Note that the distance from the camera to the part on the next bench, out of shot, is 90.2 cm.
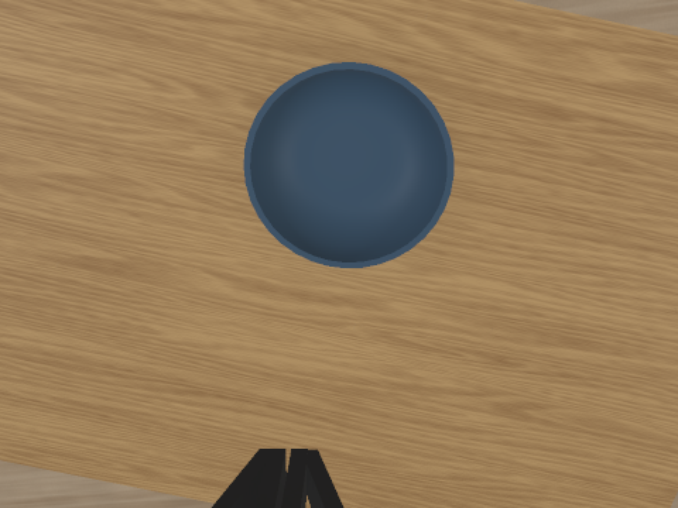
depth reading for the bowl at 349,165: 33.8 cm
